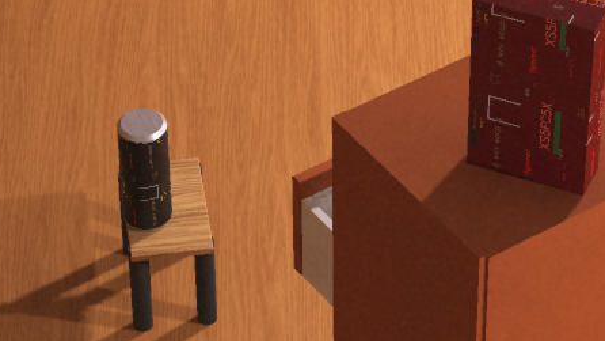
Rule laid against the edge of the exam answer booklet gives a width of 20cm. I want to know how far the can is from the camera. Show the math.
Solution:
Actual size ≈ 5.1 cm
Opposite edges: (120, 170), (169, 167)
Apparent size = sqrt((169 - 120)^2 + (170 - 167)^2) = 49 px
Focal length ≈ 2940 px
Depth = focal length * actual size / apparent size = 2940 * 5.1 / 49 = 306.0 cm
